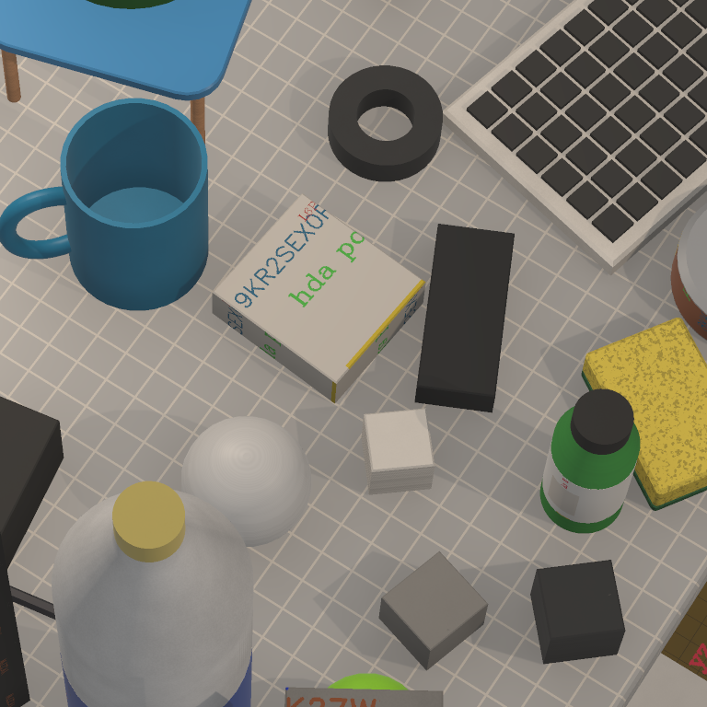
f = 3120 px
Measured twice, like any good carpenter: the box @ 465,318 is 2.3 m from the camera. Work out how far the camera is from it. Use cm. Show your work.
Depth ≈ 230.0 cm (given)
No estimate is needed, so the answer is 230.0 cm.
